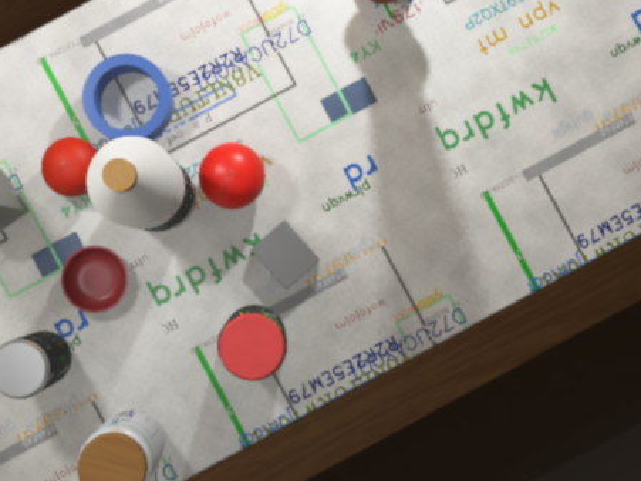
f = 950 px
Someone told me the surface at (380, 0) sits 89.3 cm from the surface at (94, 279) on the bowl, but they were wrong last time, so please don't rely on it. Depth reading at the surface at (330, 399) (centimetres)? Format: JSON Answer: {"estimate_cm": 115.3}
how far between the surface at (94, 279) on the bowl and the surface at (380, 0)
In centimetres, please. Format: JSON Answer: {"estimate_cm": 48.2}
